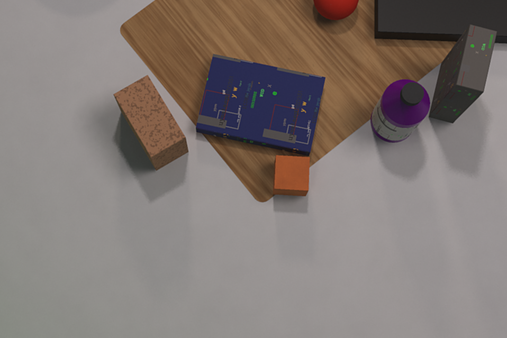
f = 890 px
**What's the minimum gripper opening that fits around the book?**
0.12 m.

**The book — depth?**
1.33 m.

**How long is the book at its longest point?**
0.17 m.

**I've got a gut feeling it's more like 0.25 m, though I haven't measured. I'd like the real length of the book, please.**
0.17 m.

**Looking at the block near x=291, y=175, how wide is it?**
0.05 m.

